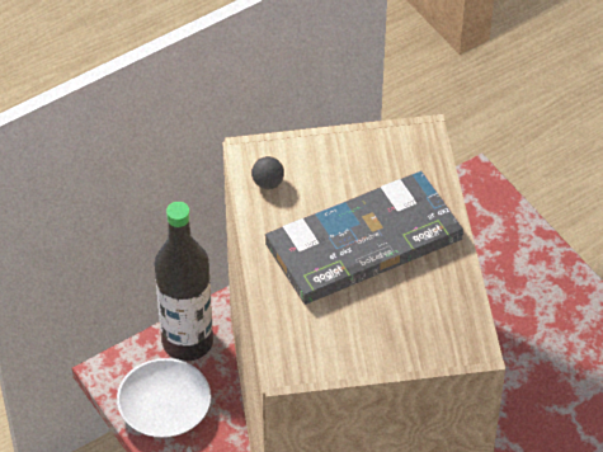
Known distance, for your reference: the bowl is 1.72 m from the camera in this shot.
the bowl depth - 1.72 m
